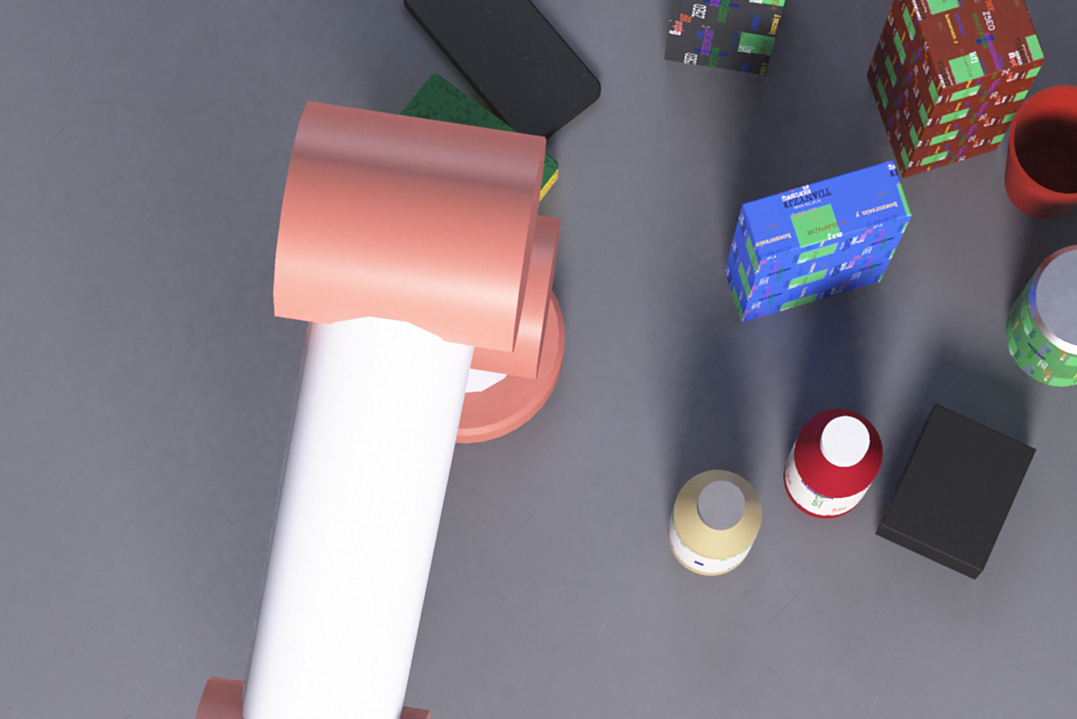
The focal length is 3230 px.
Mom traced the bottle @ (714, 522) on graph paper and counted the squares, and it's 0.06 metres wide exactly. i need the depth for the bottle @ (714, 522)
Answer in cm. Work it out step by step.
Real size = 6.0 cm (from the question)
Edges: (674, 506), (754, 538)
Apparent size = √((754 − 674)² + (538 − 506)²) = 86 px
Distance = focal length × real size / apparent size = 3230 × 6.0 / 86 = 225.3 cm
